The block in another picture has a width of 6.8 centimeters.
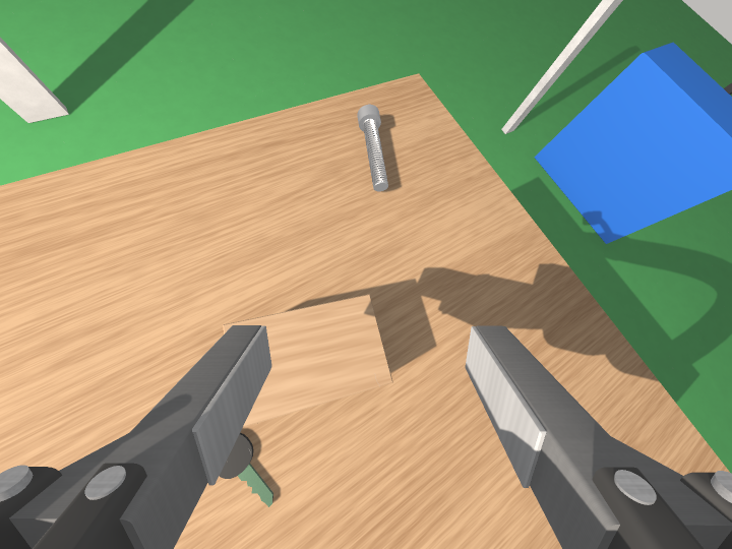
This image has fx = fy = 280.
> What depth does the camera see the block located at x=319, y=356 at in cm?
Roughly 14 centimeters.
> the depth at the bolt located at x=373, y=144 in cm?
Estimated at 21.7 centimeters.
